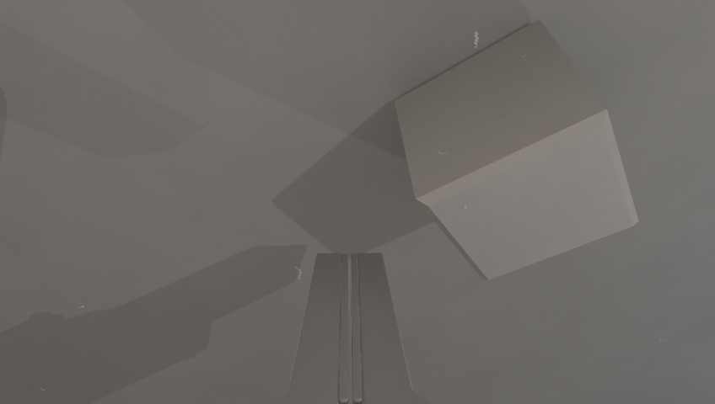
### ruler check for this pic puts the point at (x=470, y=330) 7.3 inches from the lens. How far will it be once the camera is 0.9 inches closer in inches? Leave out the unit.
6.4

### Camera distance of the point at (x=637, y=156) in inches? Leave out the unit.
4.7

